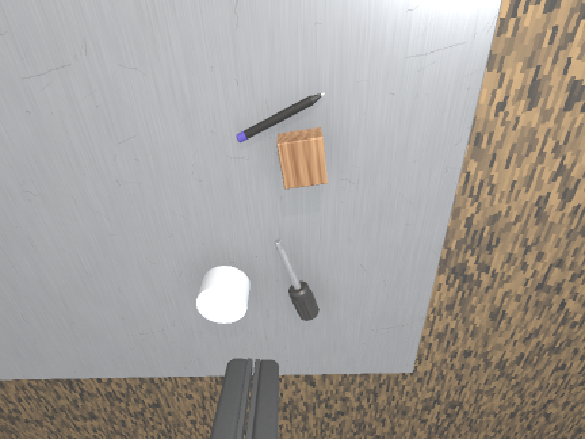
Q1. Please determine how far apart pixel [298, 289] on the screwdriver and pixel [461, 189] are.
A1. 91.8 centimeters

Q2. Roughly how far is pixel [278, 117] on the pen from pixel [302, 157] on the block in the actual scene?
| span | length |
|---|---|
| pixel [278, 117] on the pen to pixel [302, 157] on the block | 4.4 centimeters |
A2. 4.4 centimeters

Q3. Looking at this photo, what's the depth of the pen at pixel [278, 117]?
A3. 31.7 centimeters

